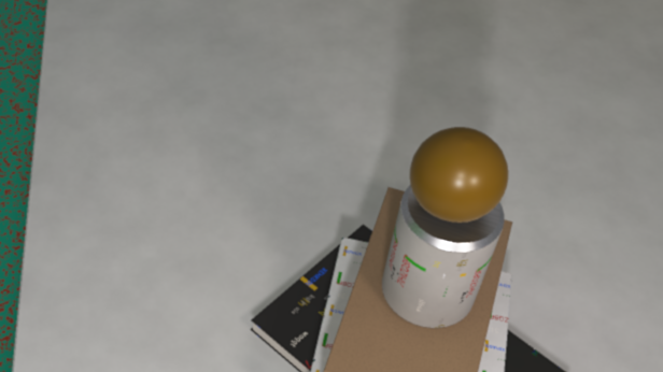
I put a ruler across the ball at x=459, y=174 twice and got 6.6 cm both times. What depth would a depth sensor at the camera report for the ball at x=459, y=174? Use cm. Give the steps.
Real span = 6.6 cm (from the question)
Endpoints: (410, 174), (507, 174)
Span in pixels = 507 - 410 = 97 px
Focal length ~ 930 px
Distance from the camera = focal length * real span / span in pixels = 930 * 6.6 / 97 = 63.3 cm
